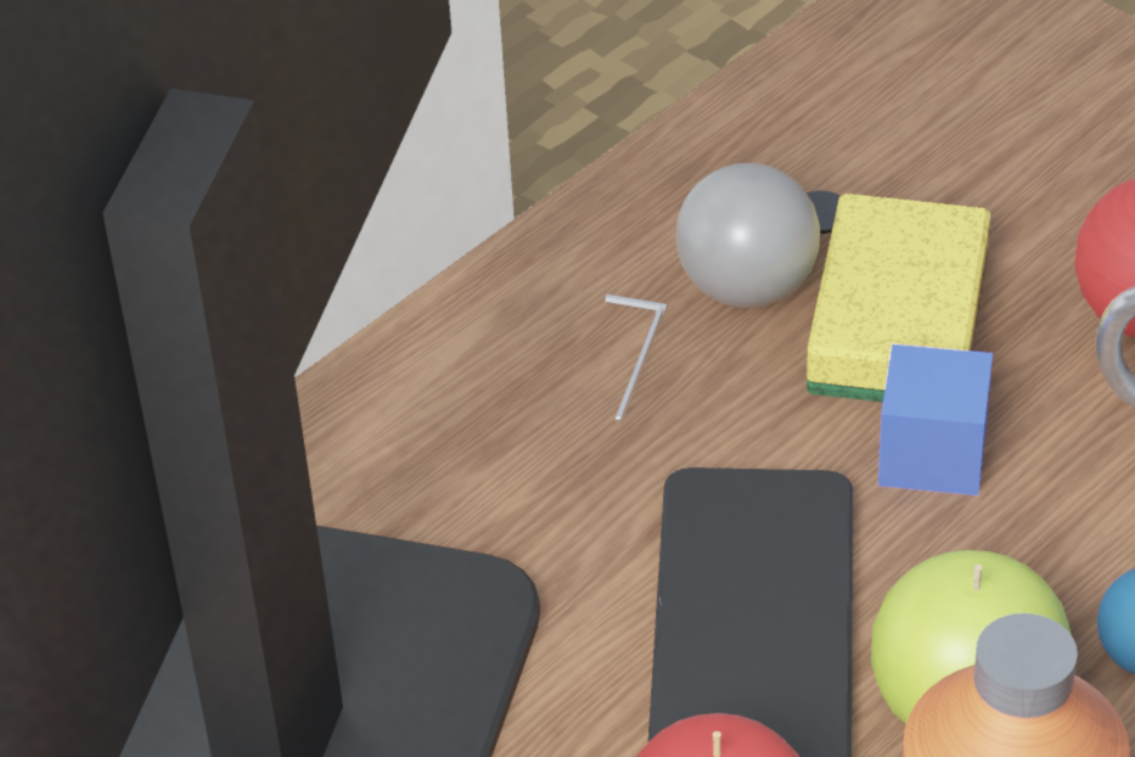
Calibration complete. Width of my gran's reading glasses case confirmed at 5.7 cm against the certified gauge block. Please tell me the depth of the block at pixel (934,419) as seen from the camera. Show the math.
Actual span ≈ 3.8 cm
Opposite edges: (882, 414), (985, 424)
Span in the image = √((985 − 882)² + (424 − 414)²) = 103 px
Focal length ≈ 3090 px
Distance = focal length × actual span ÷ span in the image = 3090 × 3.8 ÷ 103 = 114.0 cm
